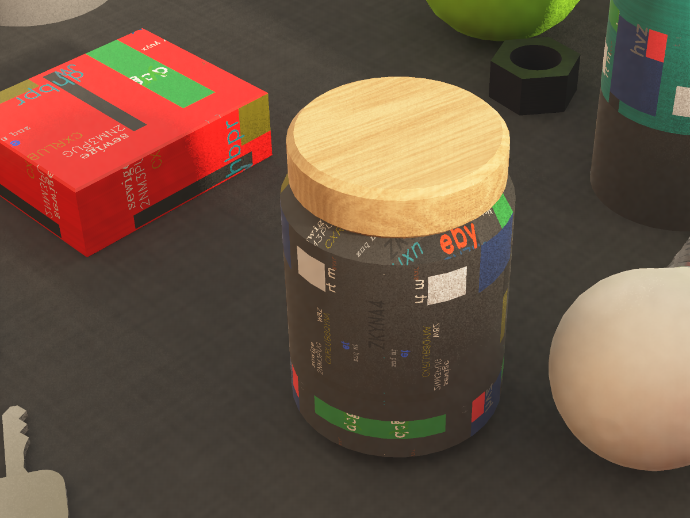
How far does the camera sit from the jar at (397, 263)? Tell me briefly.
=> Maybe 324 mm.
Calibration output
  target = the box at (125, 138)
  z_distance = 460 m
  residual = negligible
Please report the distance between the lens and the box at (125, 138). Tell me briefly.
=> Roughly 459 mm. The 460 m figure must have the wrong number or unit.
